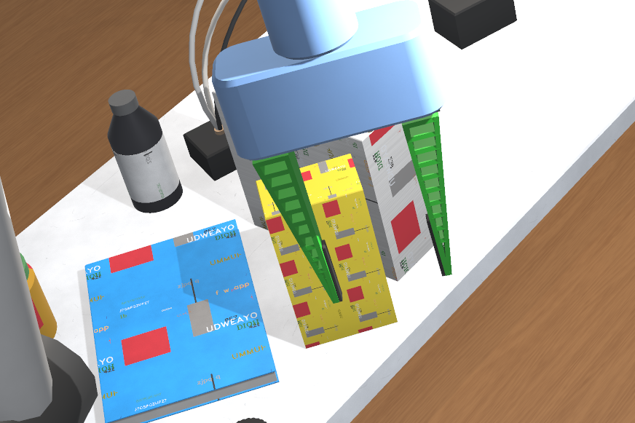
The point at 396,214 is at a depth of 152 centimeters.
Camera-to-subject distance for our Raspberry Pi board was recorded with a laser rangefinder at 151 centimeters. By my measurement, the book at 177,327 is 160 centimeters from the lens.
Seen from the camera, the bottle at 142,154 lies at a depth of 174 centimeters.
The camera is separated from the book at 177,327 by 160 centimeters.
